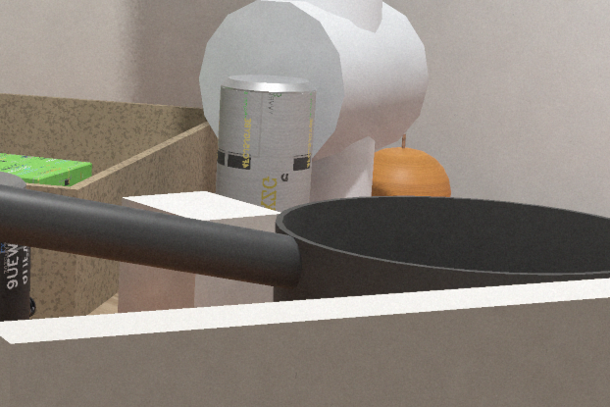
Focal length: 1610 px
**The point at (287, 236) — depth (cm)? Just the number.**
66

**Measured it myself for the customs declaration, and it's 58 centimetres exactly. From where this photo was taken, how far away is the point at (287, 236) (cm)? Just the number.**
58

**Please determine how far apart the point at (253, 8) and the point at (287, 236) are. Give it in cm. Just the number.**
27

